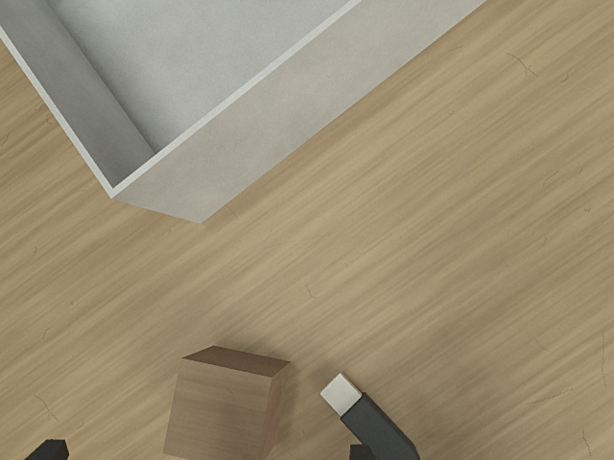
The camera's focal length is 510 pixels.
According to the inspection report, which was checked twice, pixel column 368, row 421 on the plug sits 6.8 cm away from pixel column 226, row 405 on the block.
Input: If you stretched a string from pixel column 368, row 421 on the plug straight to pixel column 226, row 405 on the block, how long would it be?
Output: 6.8 cm
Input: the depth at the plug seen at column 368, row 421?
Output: roughly 23.9 cm
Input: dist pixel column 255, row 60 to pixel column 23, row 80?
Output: roughly 13.8 cm
